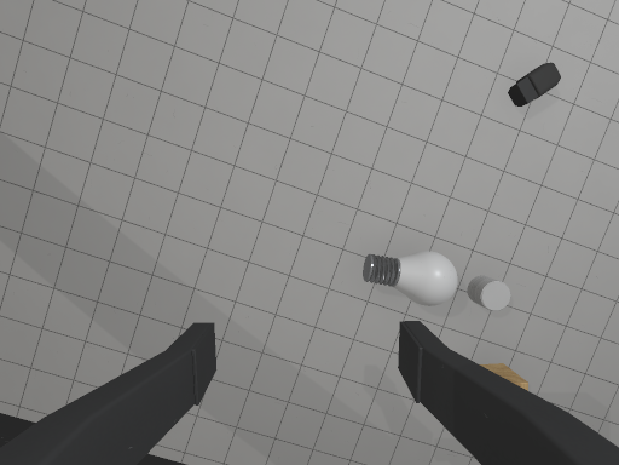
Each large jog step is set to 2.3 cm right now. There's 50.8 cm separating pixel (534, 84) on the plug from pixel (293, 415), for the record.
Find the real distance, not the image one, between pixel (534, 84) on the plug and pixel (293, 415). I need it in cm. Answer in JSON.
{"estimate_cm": 50.8}
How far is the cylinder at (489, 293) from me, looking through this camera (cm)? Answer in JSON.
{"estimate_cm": 35.7}
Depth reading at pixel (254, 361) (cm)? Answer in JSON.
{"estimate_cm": 38.3}
